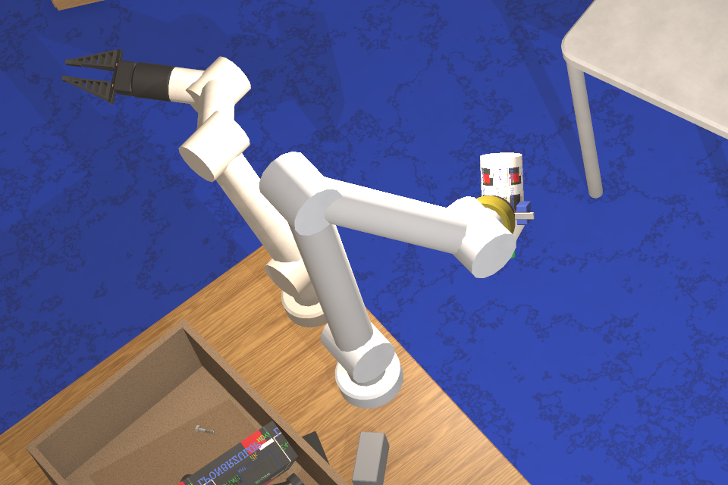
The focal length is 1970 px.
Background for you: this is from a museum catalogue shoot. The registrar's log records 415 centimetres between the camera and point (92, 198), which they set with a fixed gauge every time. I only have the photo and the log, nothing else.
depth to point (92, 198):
415 centimetres.
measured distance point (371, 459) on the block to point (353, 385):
13 centimetres.
